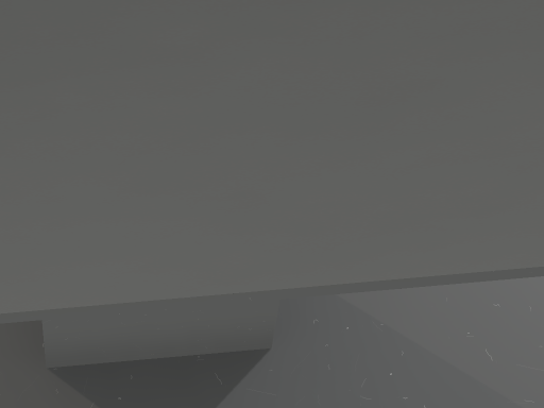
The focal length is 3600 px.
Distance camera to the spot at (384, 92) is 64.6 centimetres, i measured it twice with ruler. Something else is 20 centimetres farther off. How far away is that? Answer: 84.6 centimetres
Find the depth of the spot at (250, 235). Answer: ~73.3 centimetres
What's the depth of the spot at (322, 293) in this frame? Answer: ~78.9 centimetres
